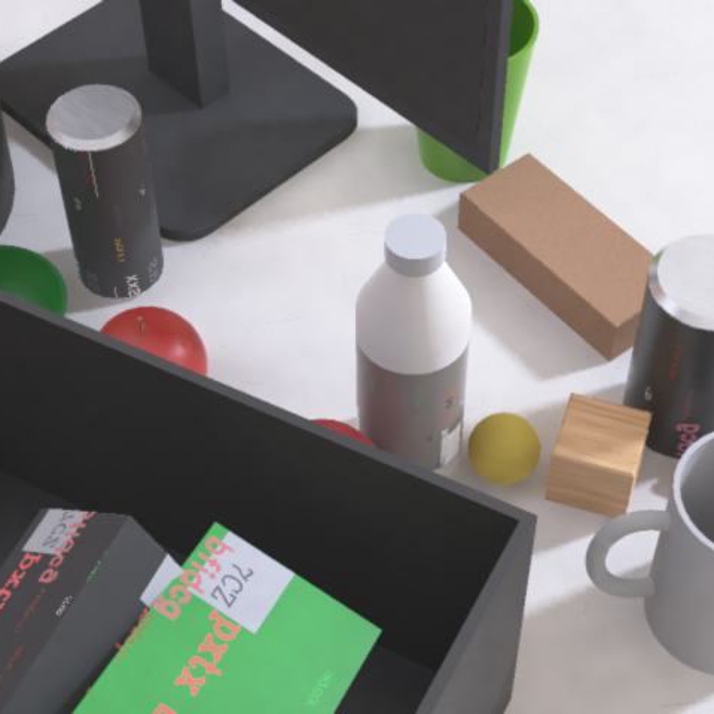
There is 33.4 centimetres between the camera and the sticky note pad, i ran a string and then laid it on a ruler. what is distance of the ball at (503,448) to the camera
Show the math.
Actual span ≈ 3.8 cm
Endpoints: (467, 448), (539, 448)
Span in the image = 539 − 467 = 72 px
Focal length ≈ 1630 px
Distance = focal length × actual span / span in the image = 1630 × 3.8 / 72 = 86.0 cm
